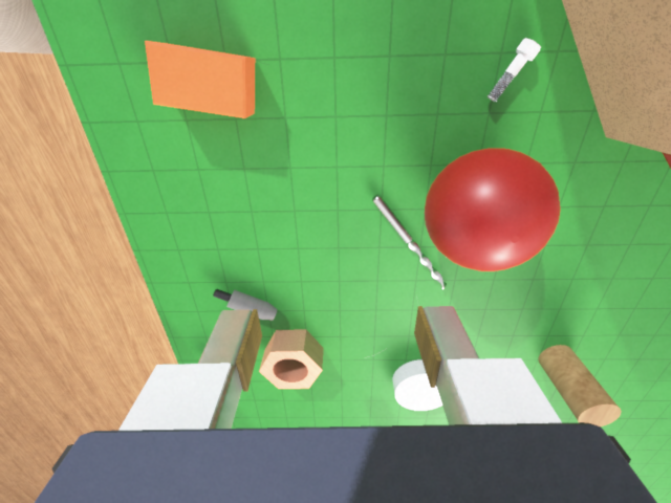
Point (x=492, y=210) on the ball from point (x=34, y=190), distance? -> Roughly 62.6 inches.
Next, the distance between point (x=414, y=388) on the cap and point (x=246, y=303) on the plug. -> My estimate is 5.5 inches.
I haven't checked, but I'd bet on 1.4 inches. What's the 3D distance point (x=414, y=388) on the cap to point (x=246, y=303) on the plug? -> Roughly 5.5 inches.
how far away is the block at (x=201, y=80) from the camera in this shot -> Somewhere near 5.2 inches.
